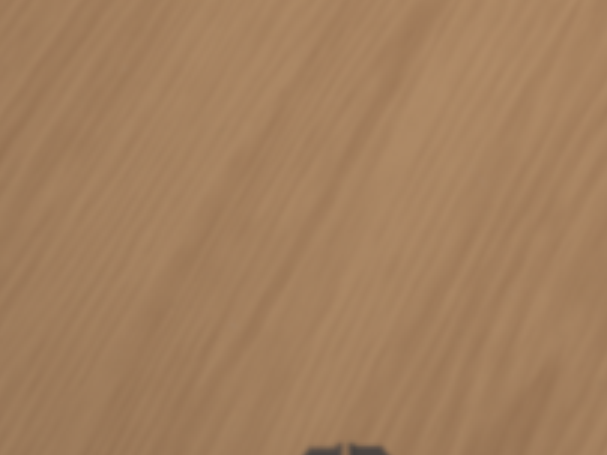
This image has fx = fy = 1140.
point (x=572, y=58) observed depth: 31.8 cm
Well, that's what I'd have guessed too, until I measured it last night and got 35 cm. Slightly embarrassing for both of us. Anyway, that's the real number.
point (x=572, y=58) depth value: 35 cm
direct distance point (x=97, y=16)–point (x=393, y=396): 16.7 cm
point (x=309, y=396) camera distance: 33.2 cm
